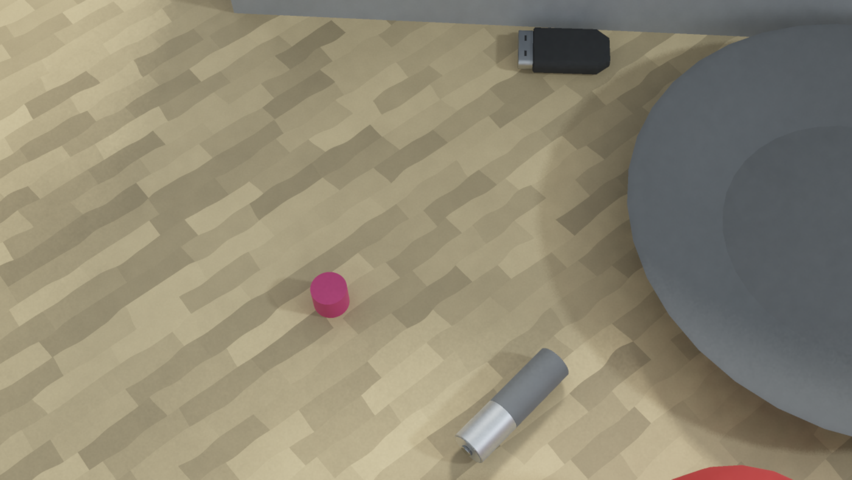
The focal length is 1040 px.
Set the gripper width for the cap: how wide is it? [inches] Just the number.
0.6
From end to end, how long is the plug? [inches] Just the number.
1.7
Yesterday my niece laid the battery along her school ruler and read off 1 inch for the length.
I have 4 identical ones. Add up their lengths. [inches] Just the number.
4
